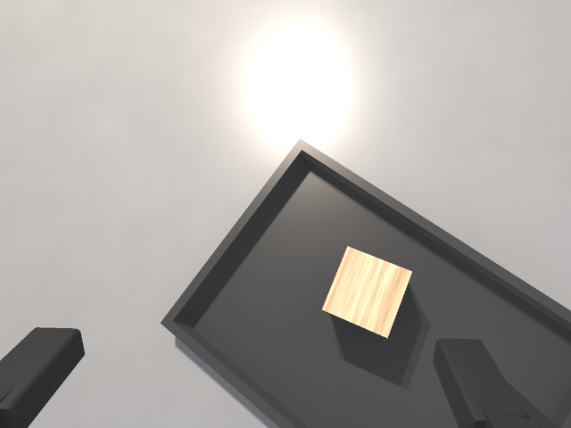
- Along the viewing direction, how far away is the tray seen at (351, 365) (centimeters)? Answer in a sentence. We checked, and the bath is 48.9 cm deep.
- The camera is separated from the tray seen at (351, 365) by 21.1 cm.
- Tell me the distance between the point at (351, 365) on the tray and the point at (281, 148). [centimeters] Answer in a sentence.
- The segment joining the point at (351, 365) on the tray and the point at (281, 148) has a length of 13.1 cm.
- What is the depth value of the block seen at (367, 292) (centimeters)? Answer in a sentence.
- The range from the camera to the block seen at (367, 292) is 18.7 cm.
